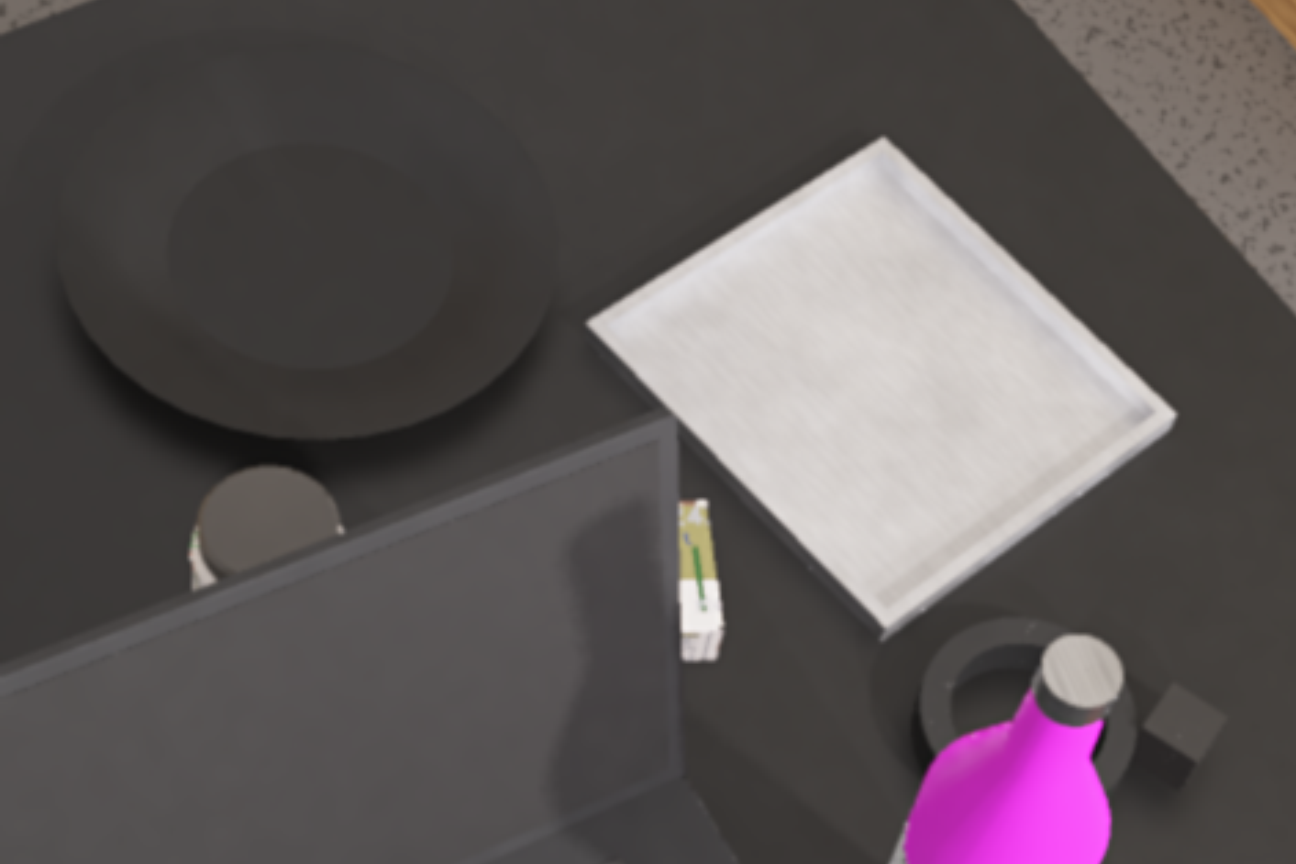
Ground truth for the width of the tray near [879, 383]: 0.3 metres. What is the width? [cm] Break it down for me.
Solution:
Real size = 30.0 cm, as given
Answer: 30.0 cm
